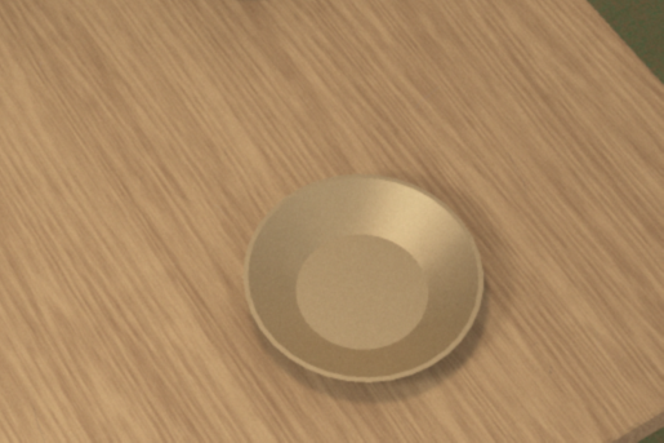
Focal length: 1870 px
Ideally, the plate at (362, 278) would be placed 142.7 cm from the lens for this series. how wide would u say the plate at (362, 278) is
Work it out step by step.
Distance from the camera ≈ 112.6 cm
Edge pixels: (244, 278), (482, 278)
Size in the image = 482 − 244 = 238 px
True size = distance from the camera × size in the image / focal length = 112.6 × 238 / 1870 = 14.3 cm
